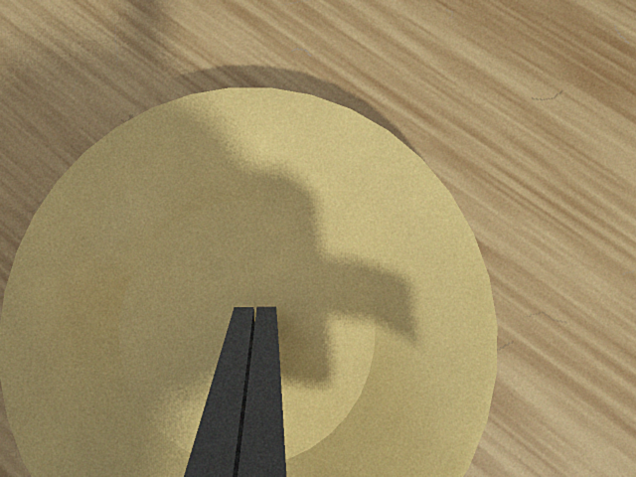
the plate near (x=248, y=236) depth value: 17.9 cm
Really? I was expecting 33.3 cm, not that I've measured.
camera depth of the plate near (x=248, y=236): 17.9 cm
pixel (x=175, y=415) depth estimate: 17.3 cm
